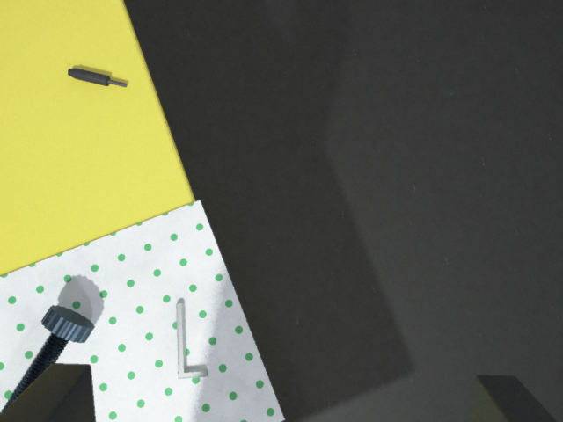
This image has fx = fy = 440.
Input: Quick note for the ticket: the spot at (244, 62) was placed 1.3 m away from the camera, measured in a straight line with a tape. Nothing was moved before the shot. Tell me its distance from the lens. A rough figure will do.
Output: It's 1.3 m away.
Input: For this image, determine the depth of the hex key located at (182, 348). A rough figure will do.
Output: The camera is 0.38 m from the hex key located at (182, 348).
